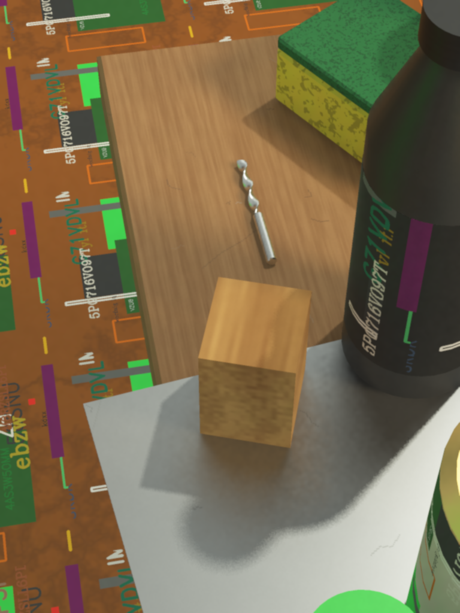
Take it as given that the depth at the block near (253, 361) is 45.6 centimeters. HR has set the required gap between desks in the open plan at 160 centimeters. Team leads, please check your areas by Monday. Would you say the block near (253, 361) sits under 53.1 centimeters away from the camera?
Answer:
yes
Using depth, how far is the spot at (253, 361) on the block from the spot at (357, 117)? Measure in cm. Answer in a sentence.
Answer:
It comes to 15.6 centimeters.
